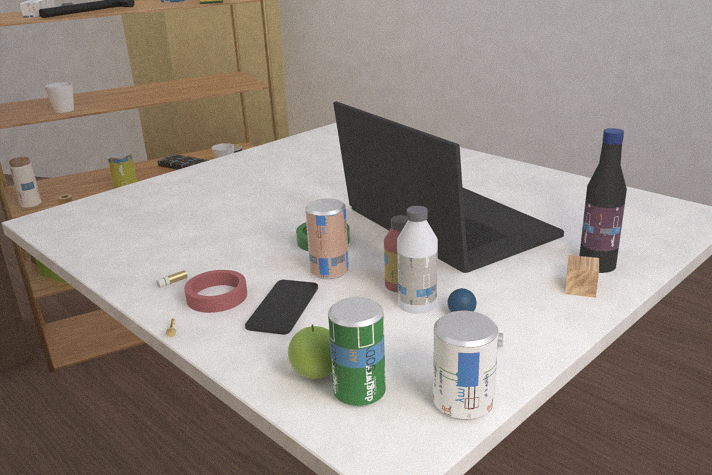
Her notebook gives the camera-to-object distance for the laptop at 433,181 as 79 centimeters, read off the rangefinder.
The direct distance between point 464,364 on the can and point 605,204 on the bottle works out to 32 centimeters.
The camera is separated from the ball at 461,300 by 70 centimeters.
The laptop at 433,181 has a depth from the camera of 79 centimeters.
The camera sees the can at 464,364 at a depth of 55 centimeters.
